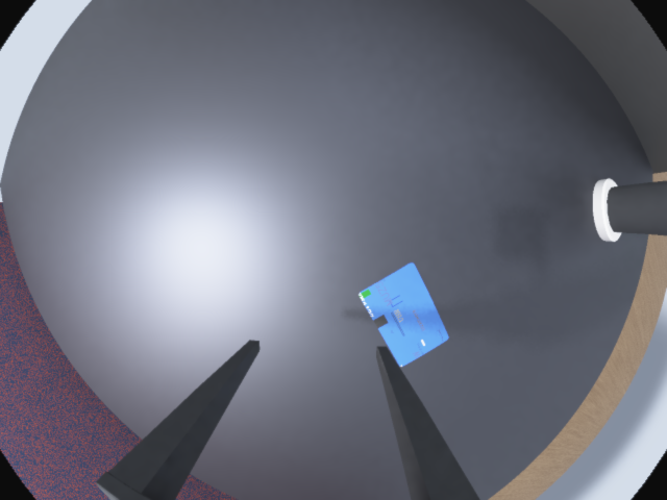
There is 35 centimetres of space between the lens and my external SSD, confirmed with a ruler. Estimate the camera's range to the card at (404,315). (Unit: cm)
20 cm
